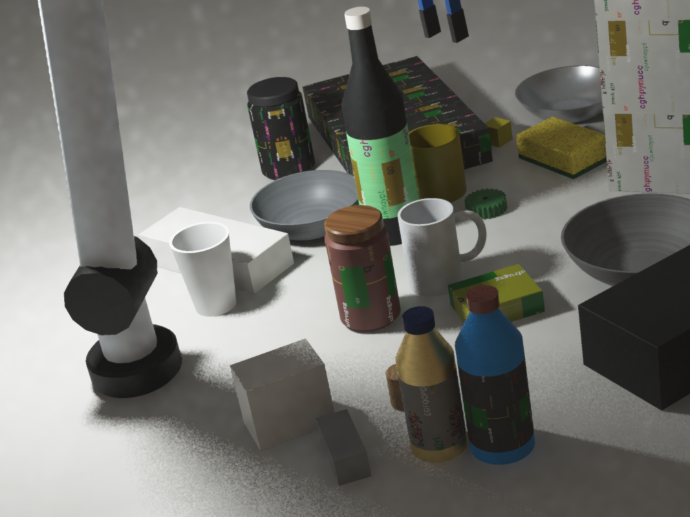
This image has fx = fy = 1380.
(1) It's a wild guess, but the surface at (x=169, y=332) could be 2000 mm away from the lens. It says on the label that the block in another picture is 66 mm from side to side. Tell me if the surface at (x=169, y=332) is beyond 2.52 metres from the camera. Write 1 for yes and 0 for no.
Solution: 0
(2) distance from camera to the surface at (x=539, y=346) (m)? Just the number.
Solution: 1.51
